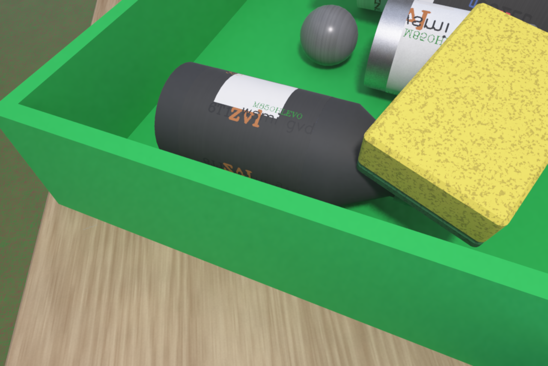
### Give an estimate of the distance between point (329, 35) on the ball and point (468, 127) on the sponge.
5.8 inches

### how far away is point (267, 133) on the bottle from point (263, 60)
5.6 inches

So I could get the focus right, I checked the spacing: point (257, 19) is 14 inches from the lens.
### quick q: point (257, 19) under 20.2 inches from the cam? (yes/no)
yes

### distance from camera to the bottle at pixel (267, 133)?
7.9 inches

